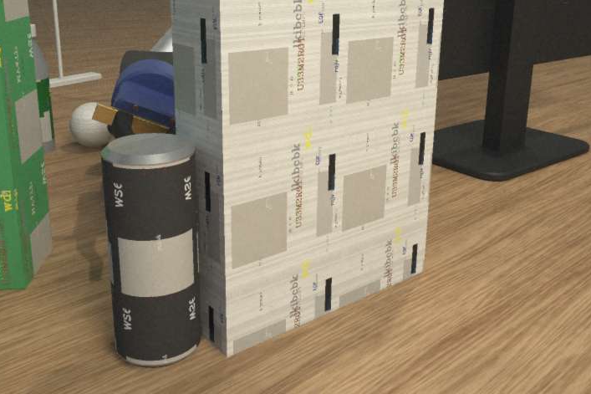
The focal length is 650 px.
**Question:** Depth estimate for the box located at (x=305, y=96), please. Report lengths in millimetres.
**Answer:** Somewhere near 390 millimetres.

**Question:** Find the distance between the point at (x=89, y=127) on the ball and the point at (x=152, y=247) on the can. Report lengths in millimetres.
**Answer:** Looks like 471 millimetres.

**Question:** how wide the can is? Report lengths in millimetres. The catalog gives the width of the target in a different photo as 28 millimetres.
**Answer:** Just about 51 millimetres.

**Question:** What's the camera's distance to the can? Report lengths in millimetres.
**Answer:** I'd say 362 millimetres.

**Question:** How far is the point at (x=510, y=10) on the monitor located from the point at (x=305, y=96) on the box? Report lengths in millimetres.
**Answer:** roughly 452 millimetres

